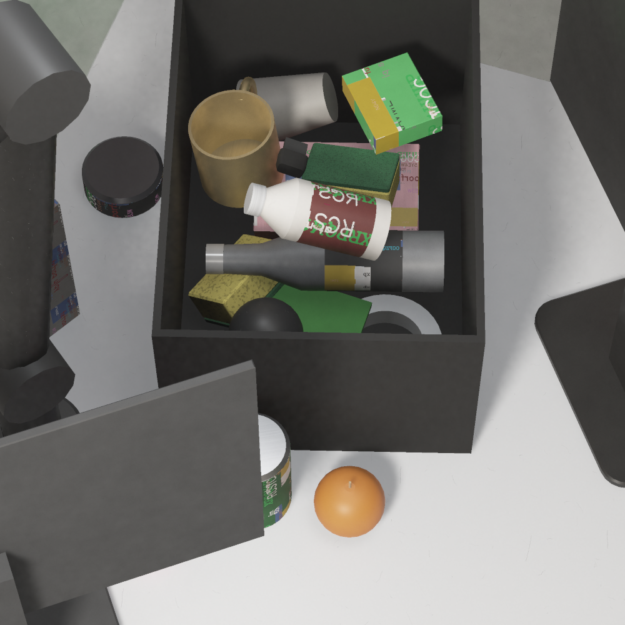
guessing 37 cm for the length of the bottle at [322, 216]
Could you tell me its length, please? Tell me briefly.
Around 14 cm, longest side.
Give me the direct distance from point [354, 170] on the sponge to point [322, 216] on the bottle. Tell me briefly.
11 cm
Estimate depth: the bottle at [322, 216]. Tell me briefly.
Roughly 208 cm.
